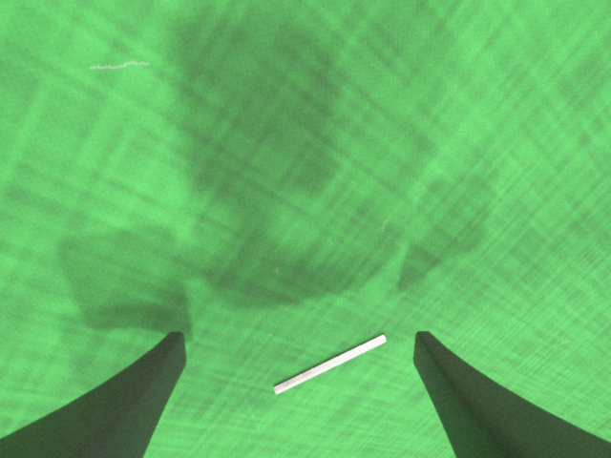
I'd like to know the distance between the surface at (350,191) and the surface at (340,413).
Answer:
12.3 centimetres
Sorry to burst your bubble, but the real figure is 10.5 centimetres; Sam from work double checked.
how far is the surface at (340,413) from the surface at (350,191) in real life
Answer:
10.5 centimetres
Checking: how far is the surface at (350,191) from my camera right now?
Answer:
9.8 centimetres
